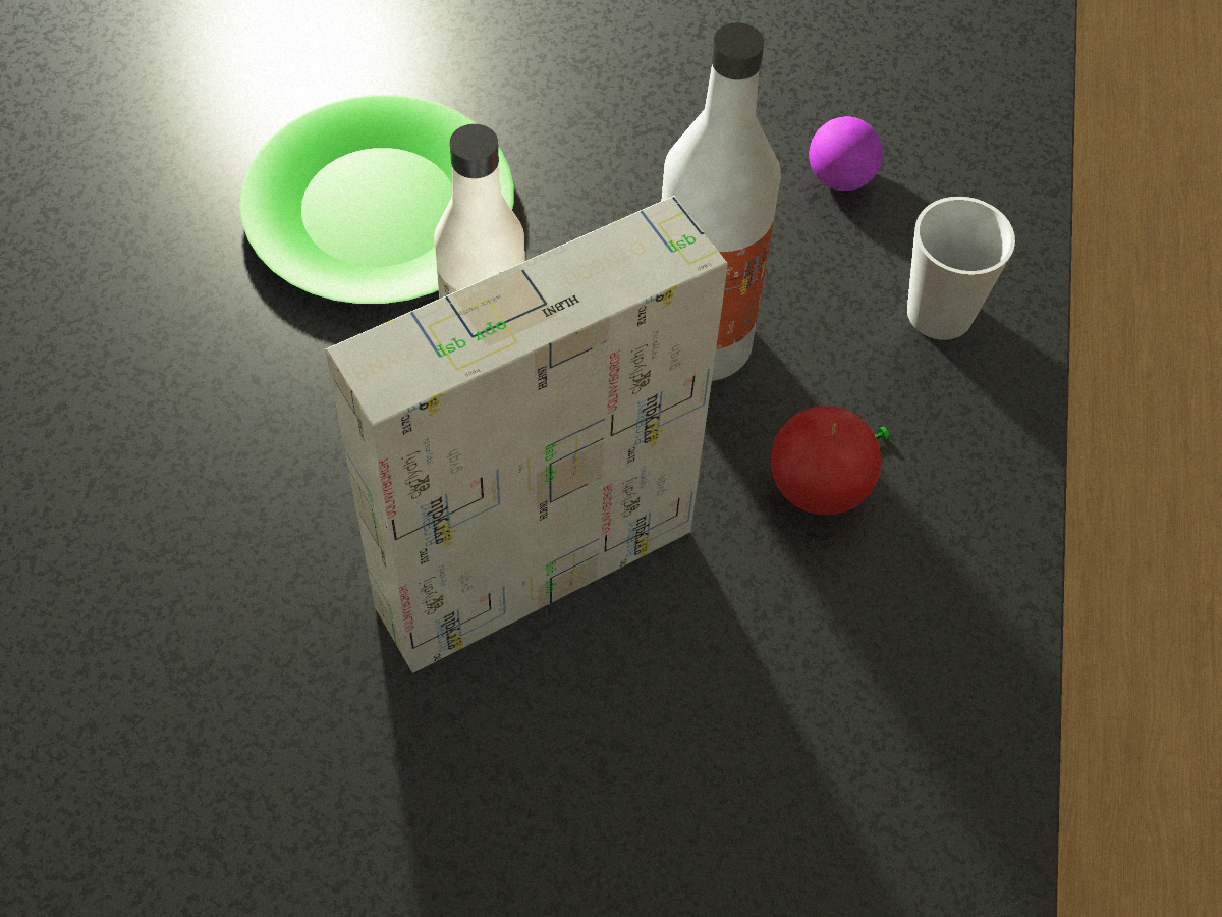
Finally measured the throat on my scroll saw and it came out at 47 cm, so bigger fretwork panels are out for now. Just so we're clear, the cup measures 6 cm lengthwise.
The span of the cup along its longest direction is 6 cm.
